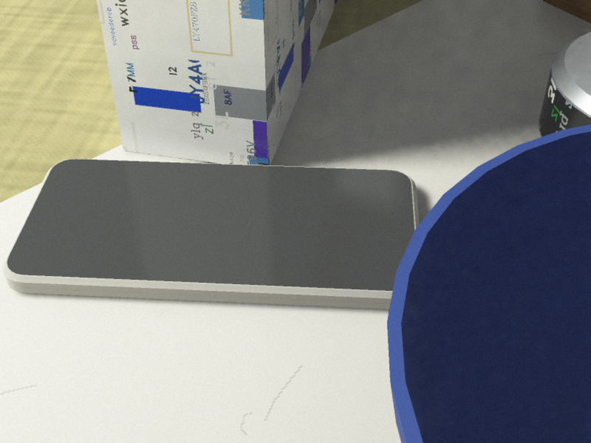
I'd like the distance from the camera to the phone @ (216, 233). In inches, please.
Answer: Maybe 11 inches.
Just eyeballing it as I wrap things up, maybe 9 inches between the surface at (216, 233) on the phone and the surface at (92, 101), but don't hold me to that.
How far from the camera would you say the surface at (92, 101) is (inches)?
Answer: That's 14.2 inches.
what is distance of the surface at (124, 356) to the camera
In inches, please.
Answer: Roughly 9.8 inches from the viewpoint.
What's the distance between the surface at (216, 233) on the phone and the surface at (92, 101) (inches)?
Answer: That's roughly 4.7 inches.
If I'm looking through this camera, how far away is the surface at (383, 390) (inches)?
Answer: Roughly 9.4 inches from the viewpoint.
